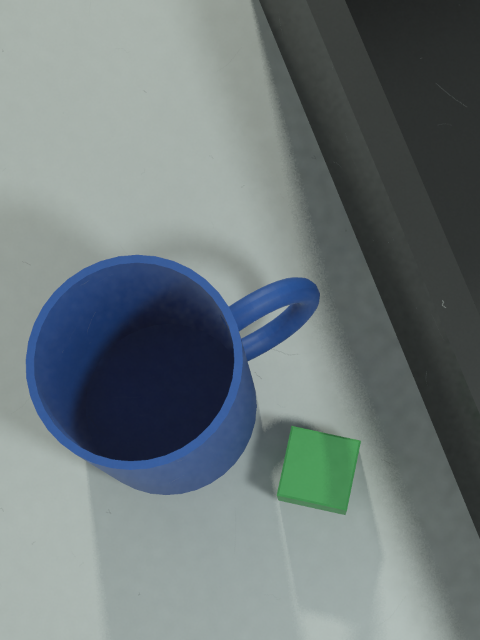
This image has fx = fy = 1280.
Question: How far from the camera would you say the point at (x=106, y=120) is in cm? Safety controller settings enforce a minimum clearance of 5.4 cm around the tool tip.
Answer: 59.1

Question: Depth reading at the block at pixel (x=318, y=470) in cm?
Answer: 52.2

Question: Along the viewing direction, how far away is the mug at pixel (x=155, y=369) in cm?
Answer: 56.1

